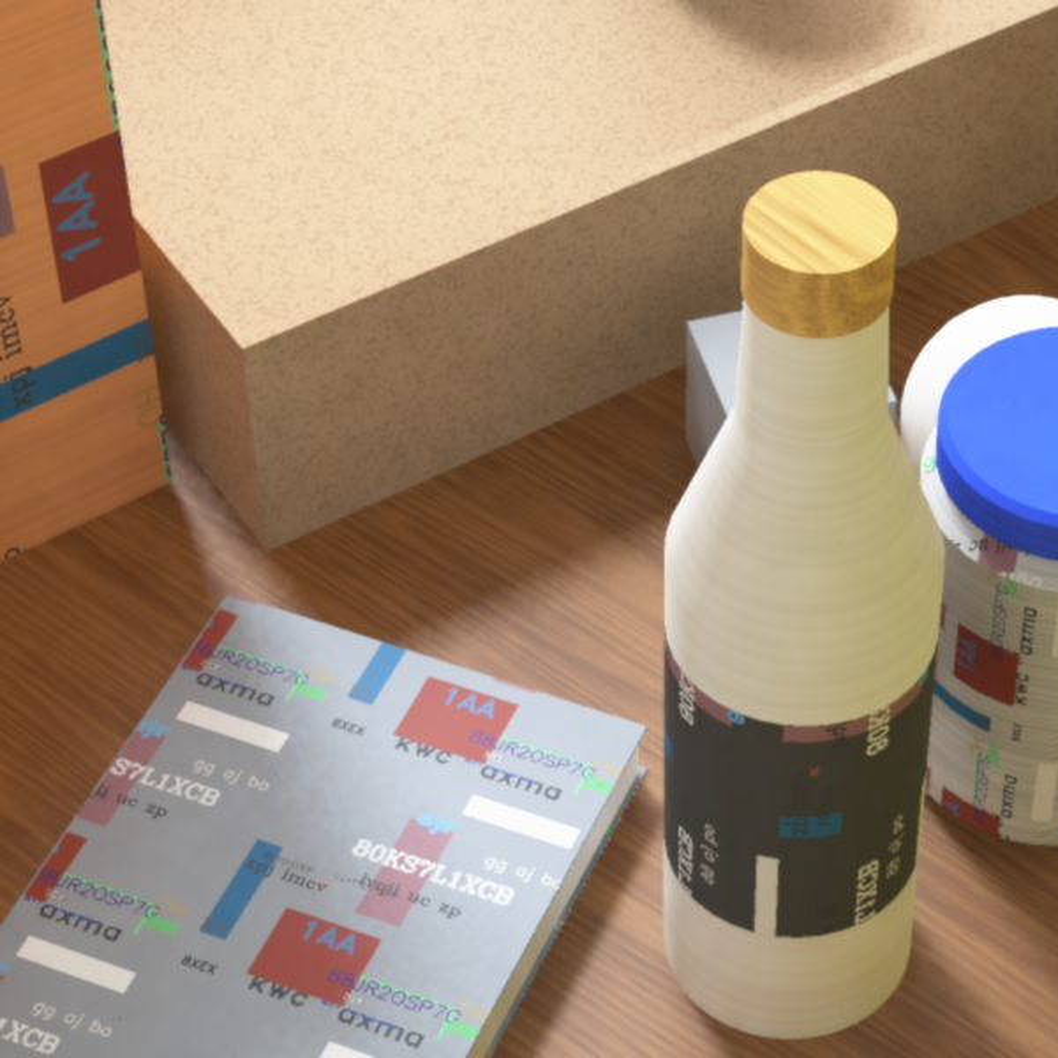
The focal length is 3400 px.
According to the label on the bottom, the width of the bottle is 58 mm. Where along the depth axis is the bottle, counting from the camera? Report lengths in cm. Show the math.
Real span ≈ 5.8 cm, as given
Endpoints: (665, 604), (940, 604)
Span in the image = 940 - 665 = 275 px
Distance = focal length · real span / span in the image = 3400 · 5.8 / 275 = 71.7 cm
